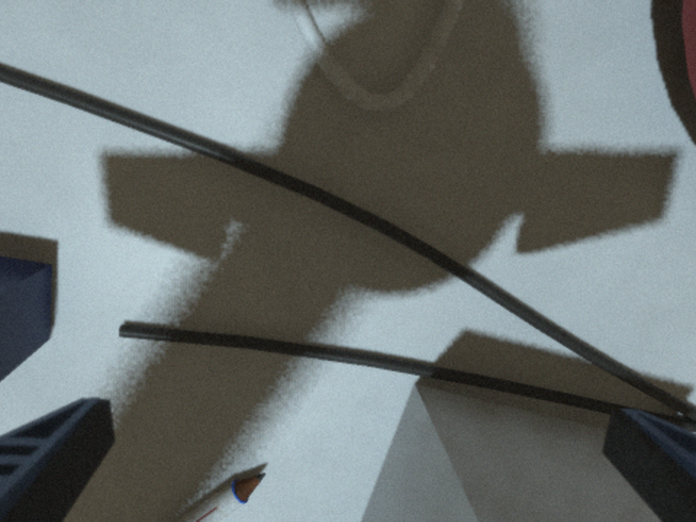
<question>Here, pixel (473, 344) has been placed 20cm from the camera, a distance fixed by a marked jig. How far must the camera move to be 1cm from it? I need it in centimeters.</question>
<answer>19cm</answer>
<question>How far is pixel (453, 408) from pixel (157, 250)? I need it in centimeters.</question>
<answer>13.5cm</answer>
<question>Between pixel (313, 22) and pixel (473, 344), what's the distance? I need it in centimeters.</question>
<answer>14.1cm</answer>
